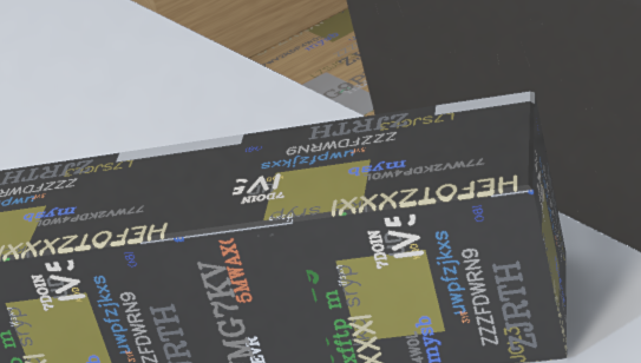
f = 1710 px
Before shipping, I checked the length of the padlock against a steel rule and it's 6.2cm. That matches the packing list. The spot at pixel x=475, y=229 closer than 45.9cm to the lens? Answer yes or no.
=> Yes.
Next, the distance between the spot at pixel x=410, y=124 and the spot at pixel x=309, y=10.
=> Close to 215.4cm.
